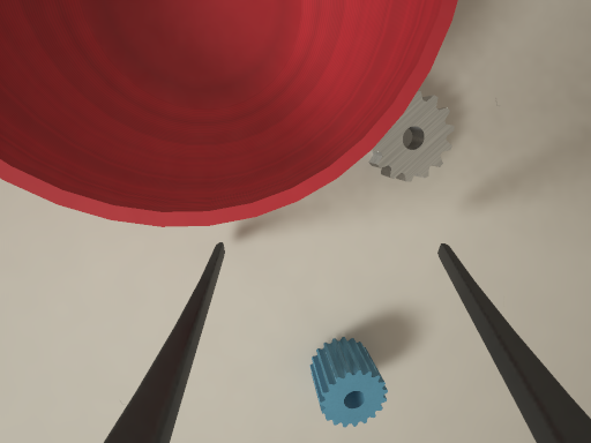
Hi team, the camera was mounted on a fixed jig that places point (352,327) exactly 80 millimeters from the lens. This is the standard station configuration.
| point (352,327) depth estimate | 80 millimeters |
